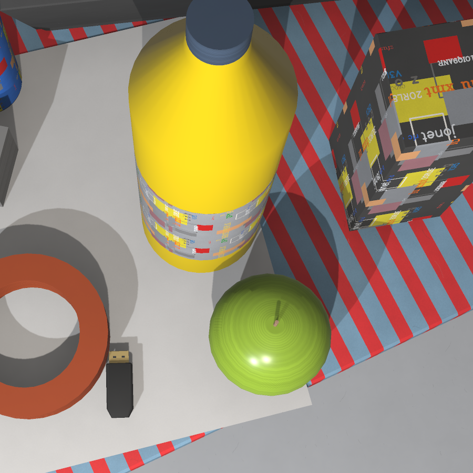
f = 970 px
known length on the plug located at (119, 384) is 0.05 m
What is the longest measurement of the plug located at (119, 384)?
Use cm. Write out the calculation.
Real size = 5.0 cm, as given
There's nothing to calculate: the length is 5.0 cm.
